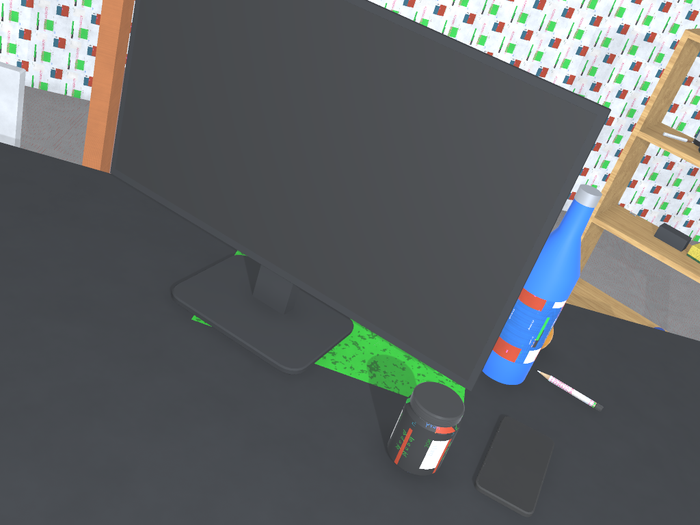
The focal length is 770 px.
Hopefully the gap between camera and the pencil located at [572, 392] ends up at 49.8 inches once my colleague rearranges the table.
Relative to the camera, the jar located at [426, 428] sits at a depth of 33.9 inches.
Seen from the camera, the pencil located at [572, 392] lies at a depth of 44.4 inches.
